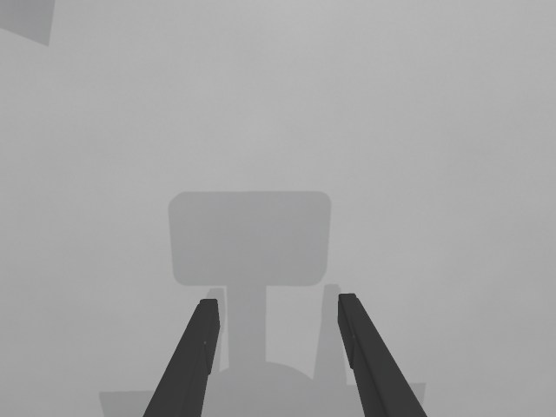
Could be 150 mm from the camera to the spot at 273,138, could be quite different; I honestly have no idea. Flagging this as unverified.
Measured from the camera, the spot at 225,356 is 161 mm away.
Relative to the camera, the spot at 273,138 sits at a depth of 126 mm.
